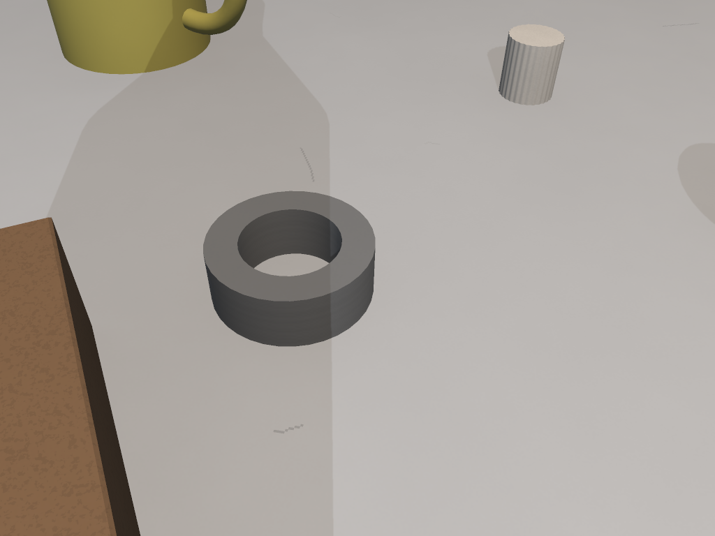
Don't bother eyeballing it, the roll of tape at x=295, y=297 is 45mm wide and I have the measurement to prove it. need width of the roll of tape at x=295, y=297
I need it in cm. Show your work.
Actual size = 4.5 cm, as given
Answer: 4.5 cm
